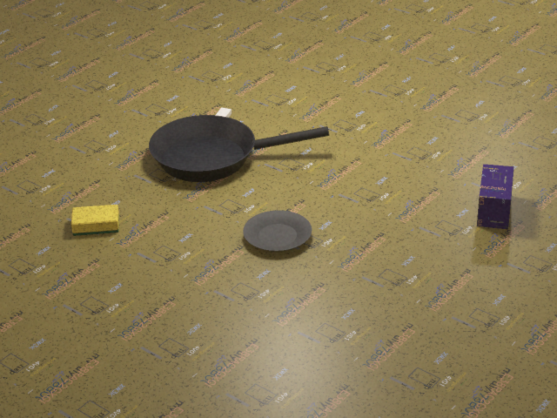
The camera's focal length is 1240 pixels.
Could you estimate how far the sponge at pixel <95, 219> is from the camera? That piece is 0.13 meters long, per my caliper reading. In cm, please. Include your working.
True size = 13.0 cm (as stated)
Edge pixels: (71, 221), (119, 218)
Size in pixels = sqrt((119 - 71)^2 + (221 - 218)^2) = 48 px
Distance from the camera = focal length * true size / size in pixels = 1240 * 13.0 / 48 = 335.8 cm
